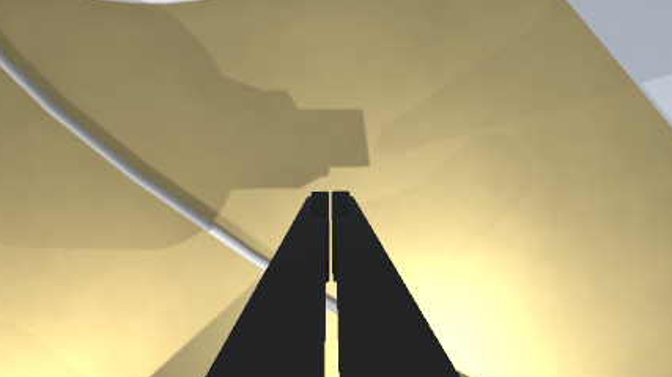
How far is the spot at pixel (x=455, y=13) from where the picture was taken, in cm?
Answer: 16.9
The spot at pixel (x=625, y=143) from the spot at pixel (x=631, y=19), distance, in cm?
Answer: 5.6
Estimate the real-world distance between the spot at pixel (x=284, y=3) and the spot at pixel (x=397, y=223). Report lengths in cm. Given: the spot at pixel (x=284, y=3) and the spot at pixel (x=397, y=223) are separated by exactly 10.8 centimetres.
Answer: 10.8
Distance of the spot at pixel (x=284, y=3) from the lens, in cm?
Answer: 17.3
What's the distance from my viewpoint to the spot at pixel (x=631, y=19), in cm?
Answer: 17.9
